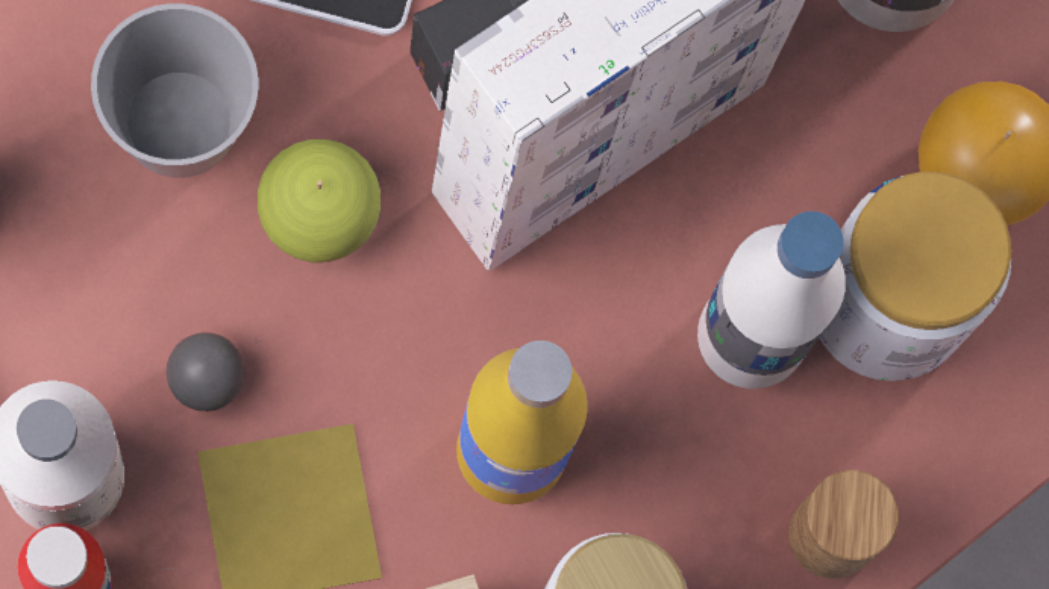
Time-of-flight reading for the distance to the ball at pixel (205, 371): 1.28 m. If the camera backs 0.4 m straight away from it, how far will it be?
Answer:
1.68 m
